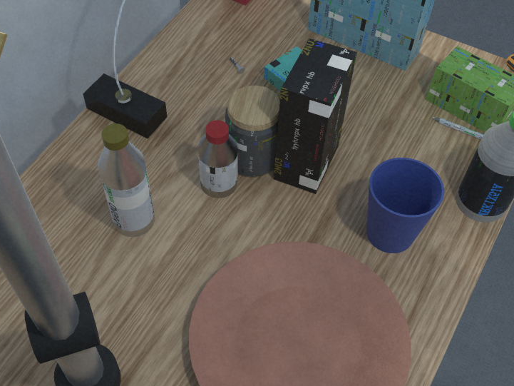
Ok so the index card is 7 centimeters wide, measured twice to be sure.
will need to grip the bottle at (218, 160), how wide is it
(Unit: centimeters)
5
